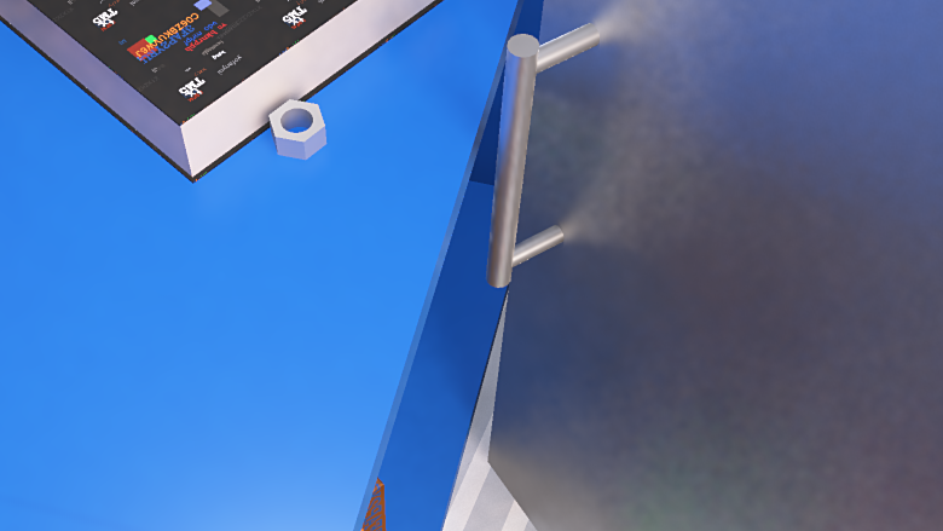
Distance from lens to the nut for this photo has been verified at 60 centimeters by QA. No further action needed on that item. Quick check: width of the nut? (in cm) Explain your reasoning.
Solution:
Depth = 60.0 cm (your figure)
Opposite edges: (271, 133), (325, 125)
Apparent span = √((325 − 271)² + (133 − 125)²) = 55 px
Focal length ≈ 1220 px
True span = depth × apparent span ÷ focal length = 60.0 × 55 ÷ 1220 = 2.7 cm
